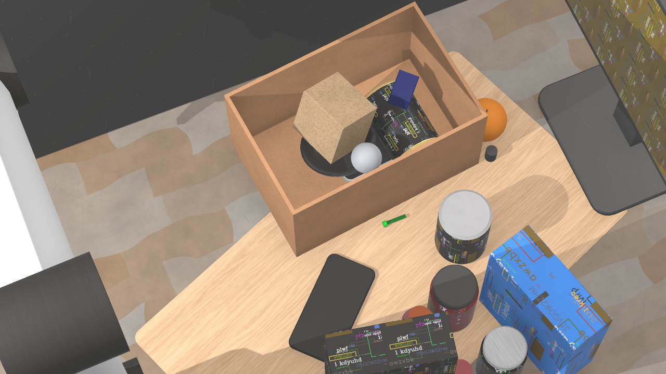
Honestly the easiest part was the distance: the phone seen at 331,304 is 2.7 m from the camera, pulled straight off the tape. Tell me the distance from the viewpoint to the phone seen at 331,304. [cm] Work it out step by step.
Depth = 270.0 cm (your figure)
Answer: 270.0 cm
